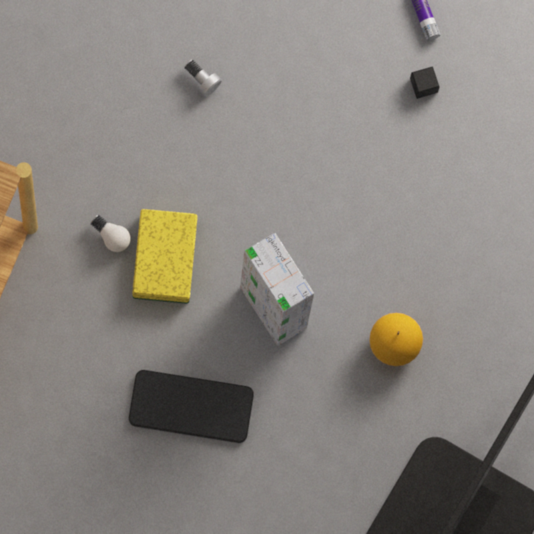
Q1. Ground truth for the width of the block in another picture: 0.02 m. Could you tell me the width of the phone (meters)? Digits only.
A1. 0.07

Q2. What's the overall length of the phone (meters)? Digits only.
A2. 0.14

